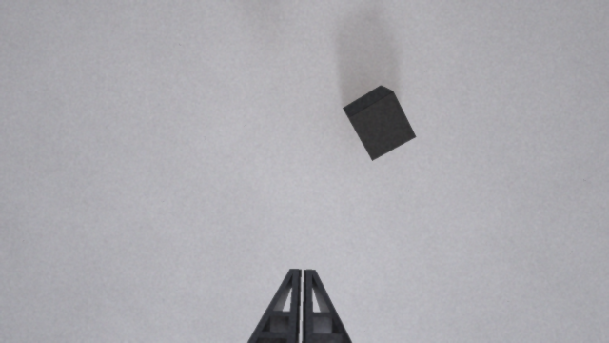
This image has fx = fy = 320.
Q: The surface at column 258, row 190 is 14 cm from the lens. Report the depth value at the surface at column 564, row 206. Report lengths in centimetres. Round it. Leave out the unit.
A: 14
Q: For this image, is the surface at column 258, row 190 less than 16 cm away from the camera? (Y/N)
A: Y
